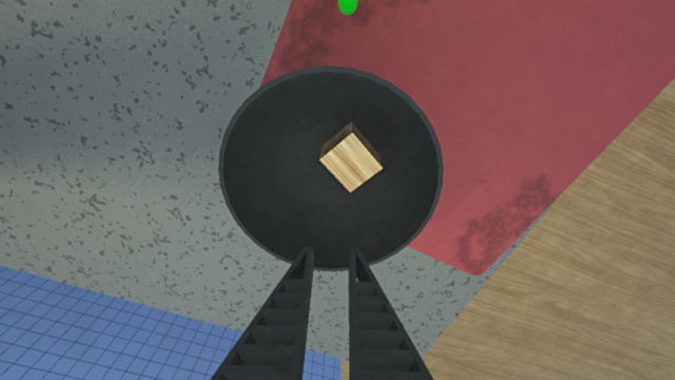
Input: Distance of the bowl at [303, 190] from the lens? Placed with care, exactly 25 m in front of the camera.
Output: I think there's been a mix-up: it looks like 24.9 cm, not 25 m.
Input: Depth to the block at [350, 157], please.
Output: Approx. 20.2 cm
